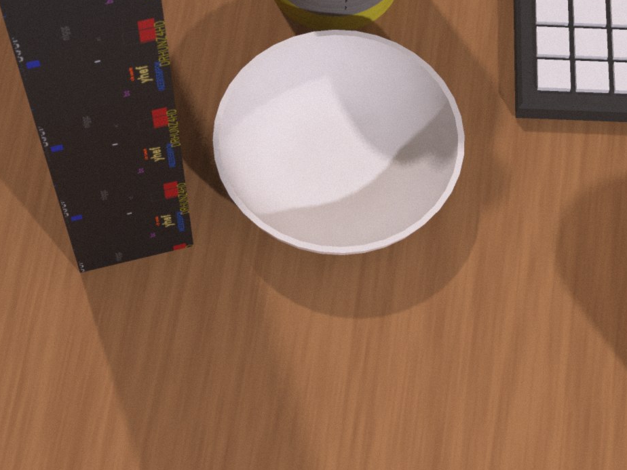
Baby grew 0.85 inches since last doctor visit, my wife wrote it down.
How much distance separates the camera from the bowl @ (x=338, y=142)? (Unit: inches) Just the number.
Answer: 31.4
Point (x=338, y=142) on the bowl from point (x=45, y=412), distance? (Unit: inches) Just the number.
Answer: 7.7
